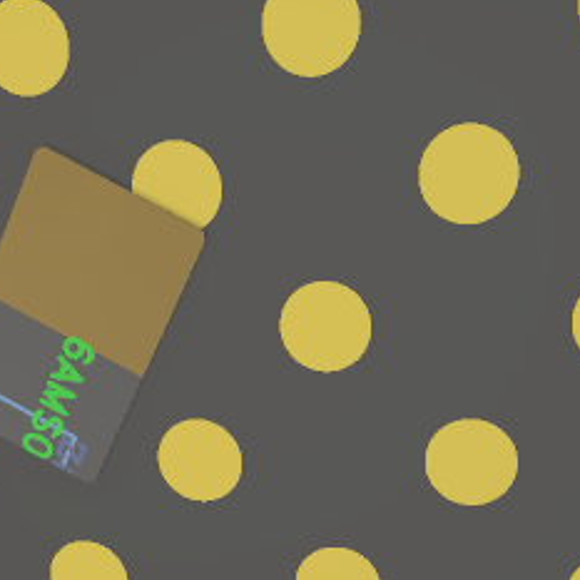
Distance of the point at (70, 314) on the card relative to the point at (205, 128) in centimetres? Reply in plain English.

It comes to 6.7 cm.

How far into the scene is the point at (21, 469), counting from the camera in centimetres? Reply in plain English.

Roughly 29.2 cm.

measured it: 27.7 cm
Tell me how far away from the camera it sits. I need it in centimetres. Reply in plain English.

From what you told me, 27.7 cm.

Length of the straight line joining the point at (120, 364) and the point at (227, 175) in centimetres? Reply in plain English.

Straight line: 6 cm.

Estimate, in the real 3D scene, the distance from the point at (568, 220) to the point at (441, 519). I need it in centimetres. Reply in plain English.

Straight line: 8.5 cm.

